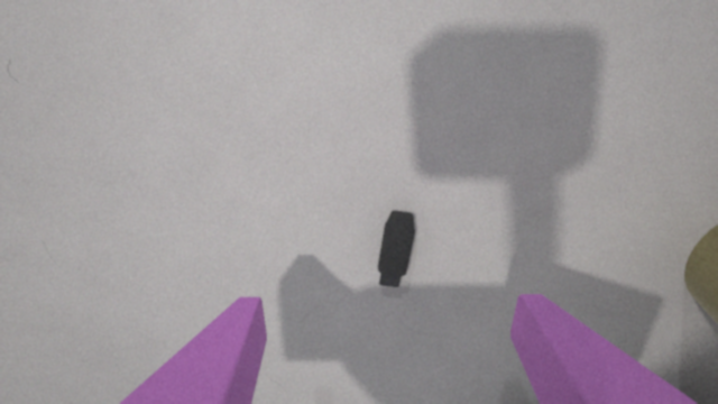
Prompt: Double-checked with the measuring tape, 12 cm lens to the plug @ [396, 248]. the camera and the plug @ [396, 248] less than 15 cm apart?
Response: Yes.

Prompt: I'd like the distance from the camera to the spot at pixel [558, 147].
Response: 11 cm.

